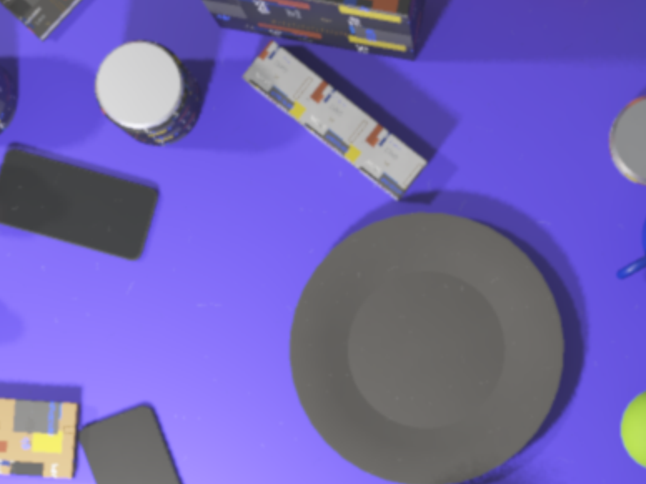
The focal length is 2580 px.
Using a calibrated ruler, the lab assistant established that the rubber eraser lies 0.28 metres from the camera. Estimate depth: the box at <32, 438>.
2.44 metres

